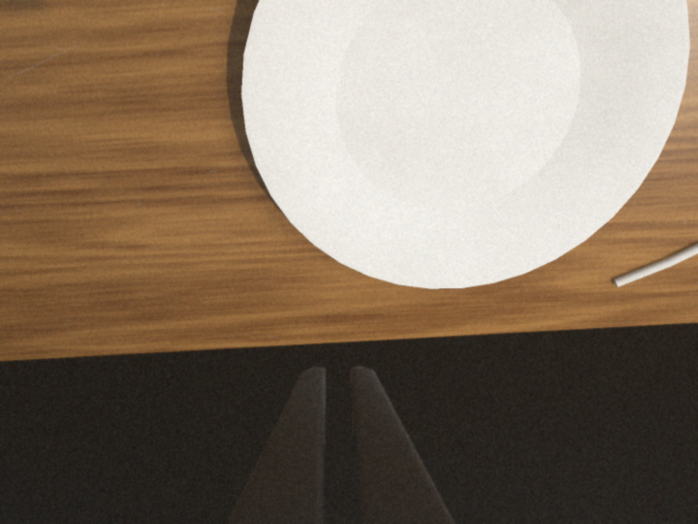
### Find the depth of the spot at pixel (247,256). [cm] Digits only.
41.3

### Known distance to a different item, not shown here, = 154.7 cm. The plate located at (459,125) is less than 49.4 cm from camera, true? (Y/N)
Y

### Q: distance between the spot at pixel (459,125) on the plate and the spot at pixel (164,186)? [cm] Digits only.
19.4

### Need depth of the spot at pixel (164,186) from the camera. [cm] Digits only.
38.3

